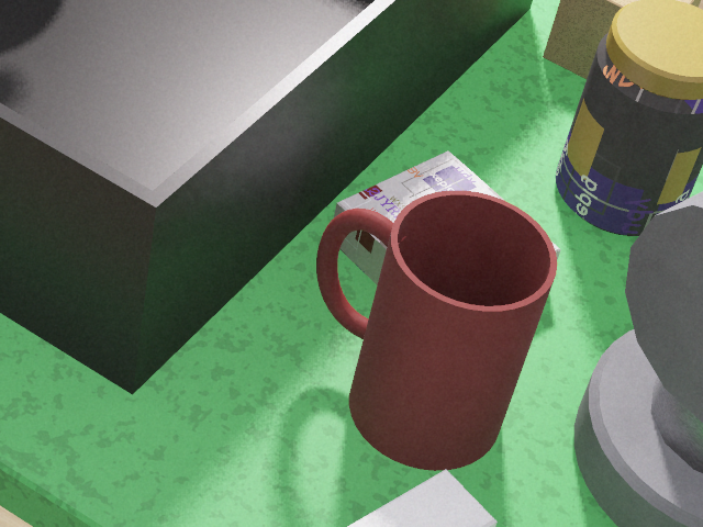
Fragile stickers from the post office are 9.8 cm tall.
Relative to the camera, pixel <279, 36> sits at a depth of 101.7 cm.
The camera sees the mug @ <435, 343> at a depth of 75.9 cm.
